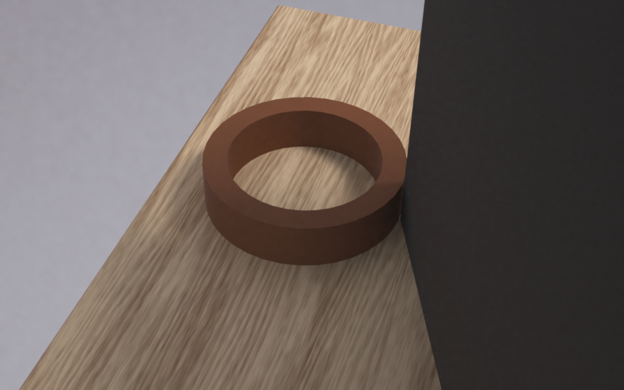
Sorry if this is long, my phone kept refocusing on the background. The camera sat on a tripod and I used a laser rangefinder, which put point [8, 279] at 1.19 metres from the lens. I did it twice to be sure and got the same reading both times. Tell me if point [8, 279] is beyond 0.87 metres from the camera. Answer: yep
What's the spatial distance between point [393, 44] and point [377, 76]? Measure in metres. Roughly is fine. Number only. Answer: 0.03
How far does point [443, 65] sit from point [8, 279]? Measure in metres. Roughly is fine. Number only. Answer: 1.02
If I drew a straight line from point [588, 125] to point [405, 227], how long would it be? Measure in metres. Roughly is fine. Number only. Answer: 0.19
